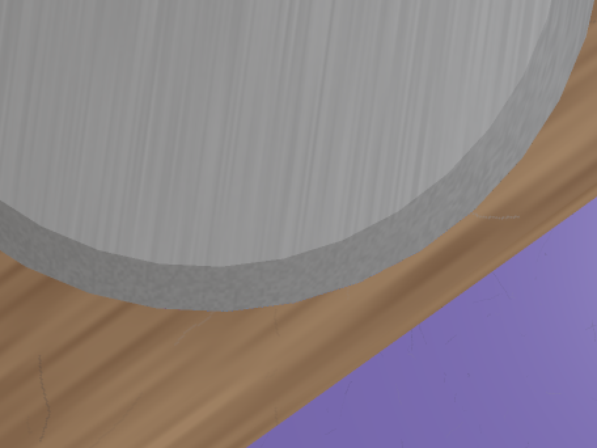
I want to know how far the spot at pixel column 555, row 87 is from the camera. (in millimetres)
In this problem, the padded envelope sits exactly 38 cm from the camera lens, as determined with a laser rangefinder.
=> about 146 mm
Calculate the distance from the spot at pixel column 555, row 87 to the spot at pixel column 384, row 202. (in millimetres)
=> about 18 mm
